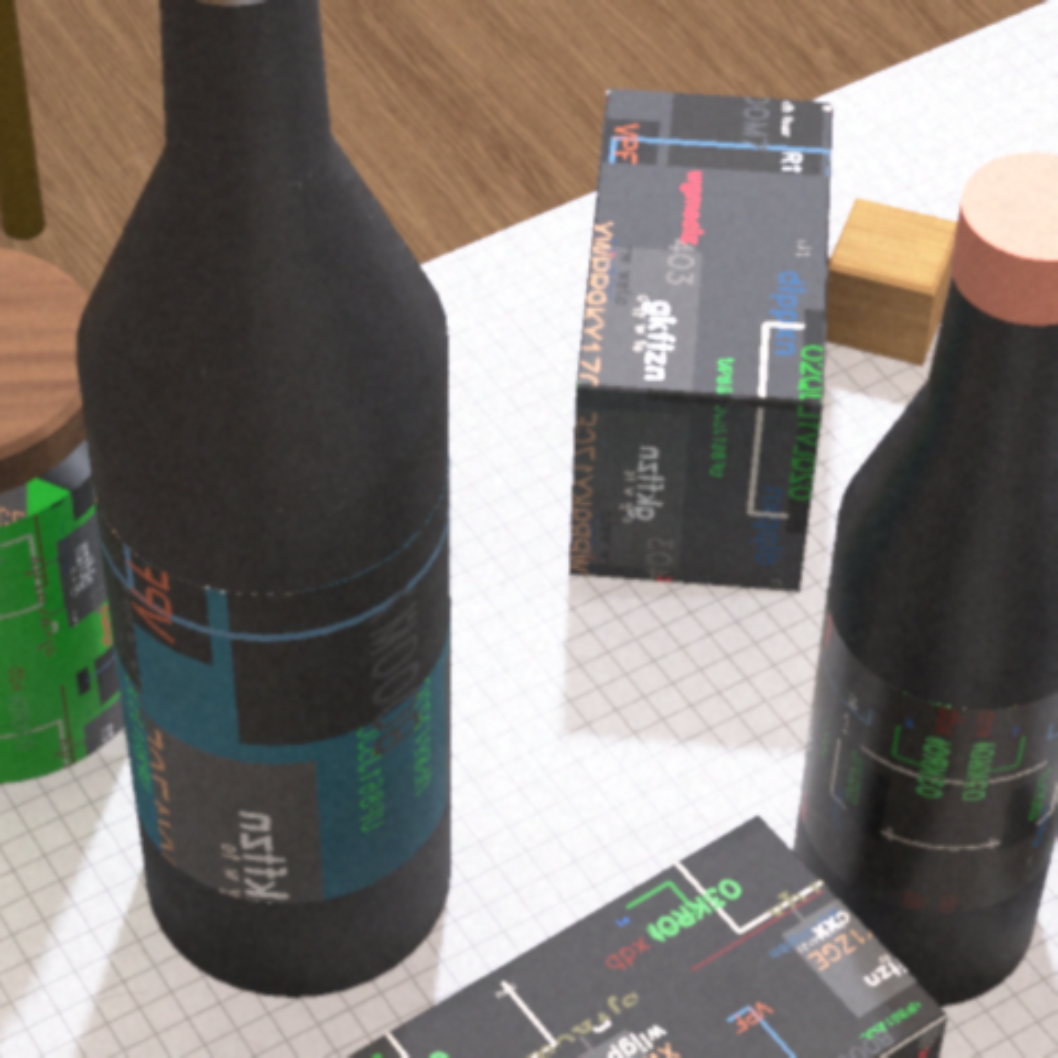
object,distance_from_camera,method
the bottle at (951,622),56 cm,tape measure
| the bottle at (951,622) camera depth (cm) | 56 |
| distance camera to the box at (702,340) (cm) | 69 |
